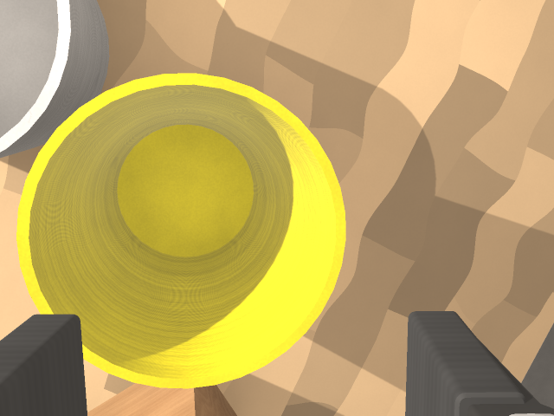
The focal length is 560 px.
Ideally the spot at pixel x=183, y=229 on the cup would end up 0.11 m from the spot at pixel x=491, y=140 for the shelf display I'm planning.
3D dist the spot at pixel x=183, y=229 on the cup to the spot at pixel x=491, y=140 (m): 0.15
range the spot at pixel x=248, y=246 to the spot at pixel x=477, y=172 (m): 0.12
